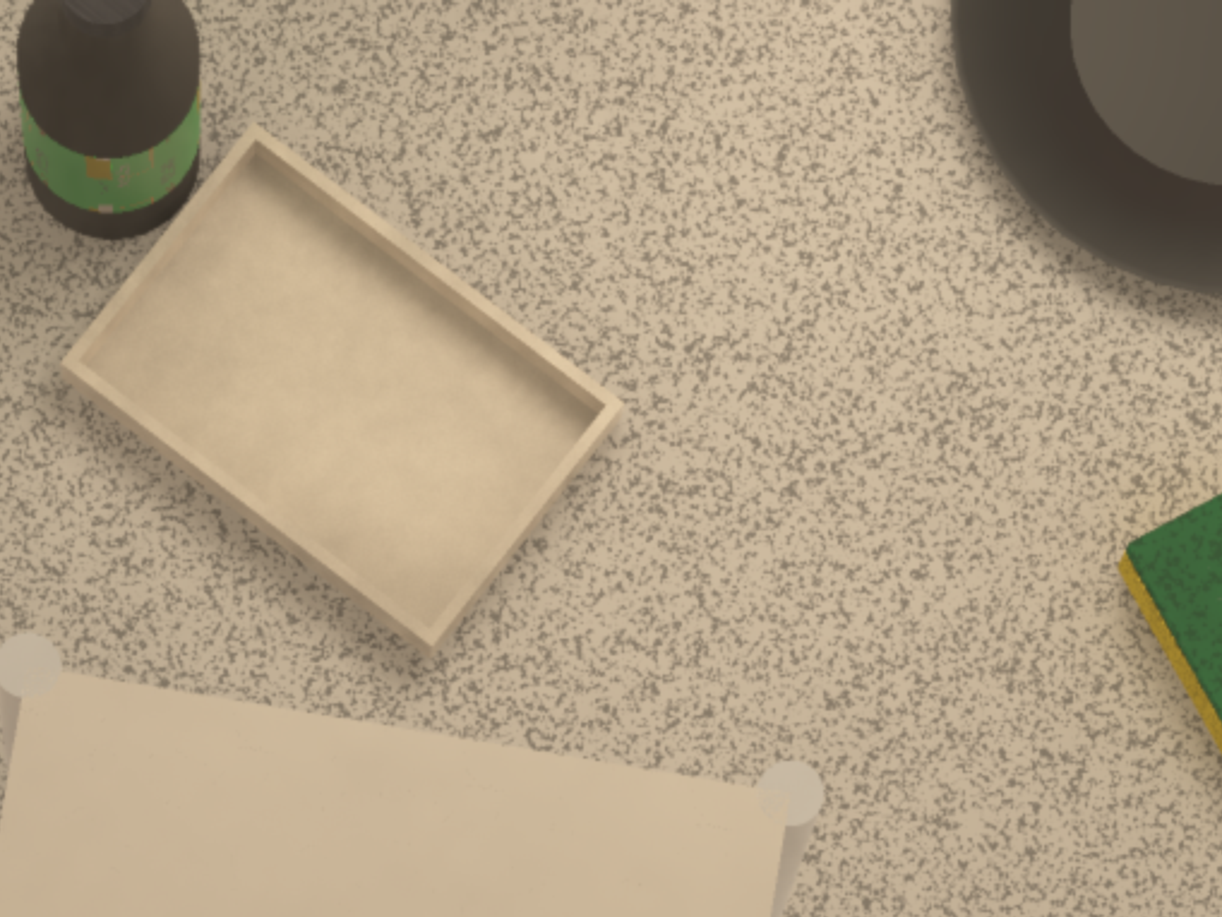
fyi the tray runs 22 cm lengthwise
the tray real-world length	22 cm
